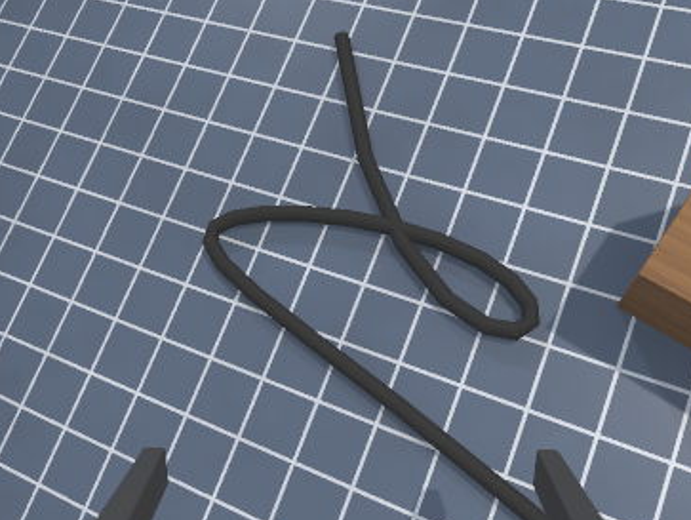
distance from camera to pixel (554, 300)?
23.1cm

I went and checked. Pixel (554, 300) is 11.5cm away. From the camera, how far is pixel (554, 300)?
11.5cm

